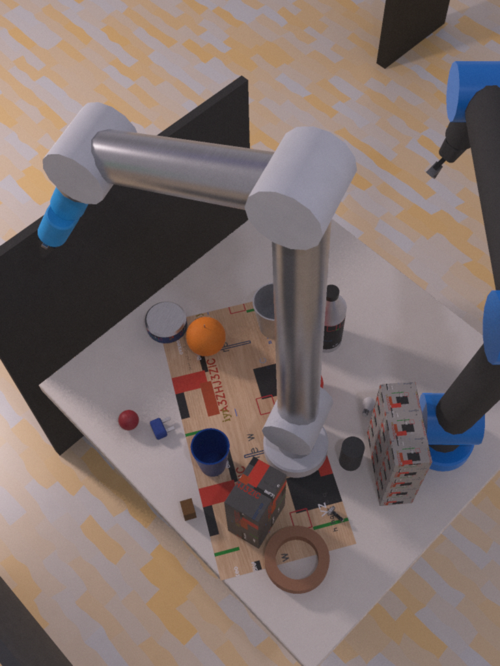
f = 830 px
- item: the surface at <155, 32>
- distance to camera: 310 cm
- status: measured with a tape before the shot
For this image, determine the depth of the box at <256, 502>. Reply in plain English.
It's 137 cm away.

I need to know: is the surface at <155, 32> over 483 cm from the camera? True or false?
False.

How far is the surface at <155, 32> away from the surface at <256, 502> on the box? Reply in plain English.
I get 226 cm.

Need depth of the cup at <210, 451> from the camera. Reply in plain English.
It's 158 cm away.

